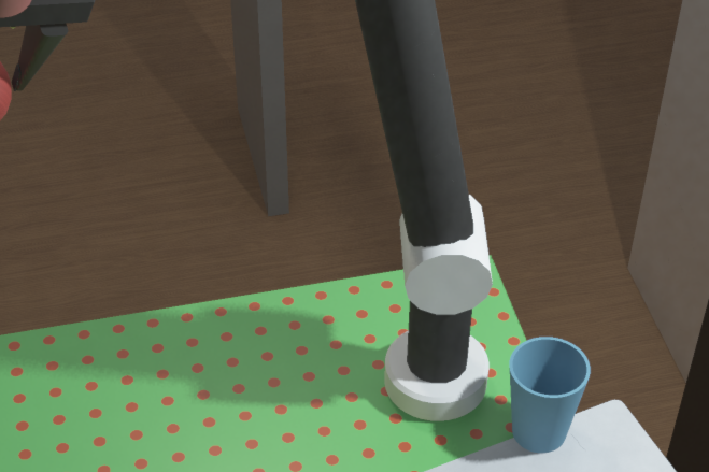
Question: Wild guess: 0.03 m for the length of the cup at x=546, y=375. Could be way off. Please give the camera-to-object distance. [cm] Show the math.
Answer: Physical size: about 10.7 cm
Opposite edges: (520, 444), (560, 339)
Size in pixels = sqrt((560 - 520)^2 + (444 - 339)^2) = 112 px
Focal length: about 1460 px
Distance = focal length * physical size / size in pixels = 1460 * 10.7 / 112 = 139.5 cm
